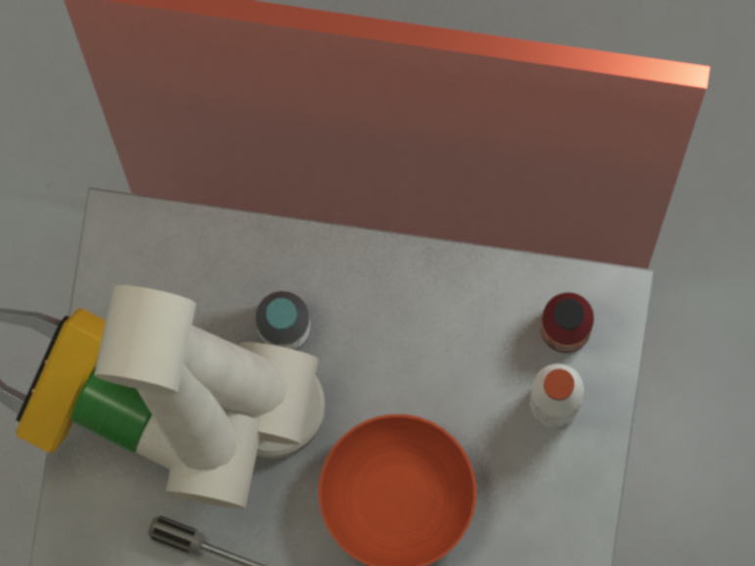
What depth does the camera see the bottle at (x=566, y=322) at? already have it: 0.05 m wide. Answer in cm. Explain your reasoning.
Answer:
Actual size ≈ 5.0 cm (from the question)
Opposite edges: (541, 322), (593, 322)
Apparent size = 593 − 541 = 52 px
Focal length ≈ 5140 px
Distance = focal length × actual size ÷ apparent size = 5140 × 5.0 ÷ 52 = 494.2 cm
